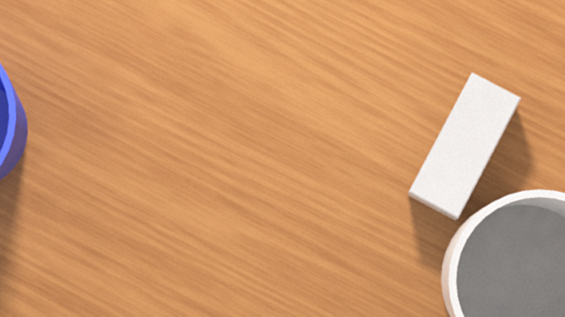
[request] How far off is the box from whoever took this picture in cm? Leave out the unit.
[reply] 93.2
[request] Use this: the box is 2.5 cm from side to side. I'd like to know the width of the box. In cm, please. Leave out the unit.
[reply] 2.5
